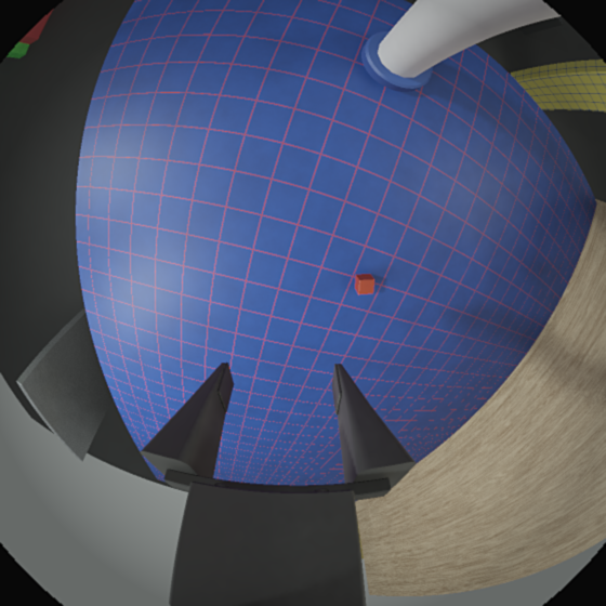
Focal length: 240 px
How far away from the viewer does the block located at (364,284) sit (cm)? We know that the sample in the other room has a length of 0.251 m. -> Its depth is about 30.9 centimetres.
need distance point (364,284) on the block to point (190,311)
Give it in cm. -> It comes to 25.7 centimetres.
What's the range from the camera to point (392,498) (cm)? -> Around 77.4 centimetres.
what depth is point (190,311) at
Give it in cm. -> Around 34.1 centimetres.
